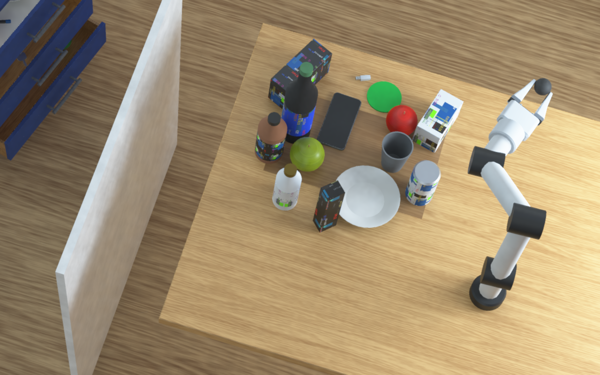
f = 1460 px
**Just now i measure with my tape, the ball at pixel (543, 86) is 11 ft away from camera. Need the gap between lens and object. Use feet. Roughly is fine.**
11 ft.

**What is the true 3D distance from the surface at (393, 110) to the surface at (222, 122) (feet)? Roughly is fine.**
About 3 ft.

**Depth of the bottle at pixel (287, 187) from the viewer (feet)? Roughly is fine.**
About 11 ft.

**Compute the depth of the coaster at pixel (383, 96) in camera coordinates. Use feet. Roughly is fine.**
About 12 ft.

